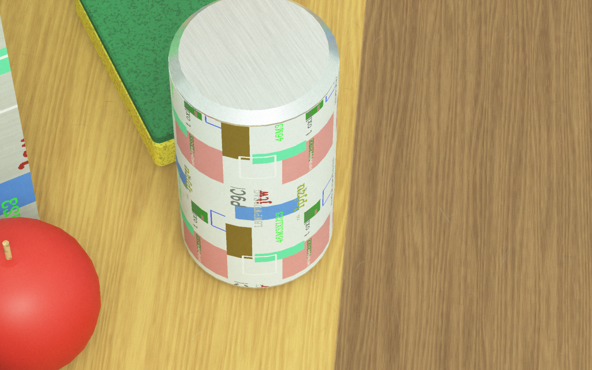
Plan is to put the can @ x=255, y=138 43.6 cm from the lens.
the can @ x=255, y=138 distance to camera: 68.8 cm
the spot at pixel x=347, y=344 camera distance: 175.7 cm
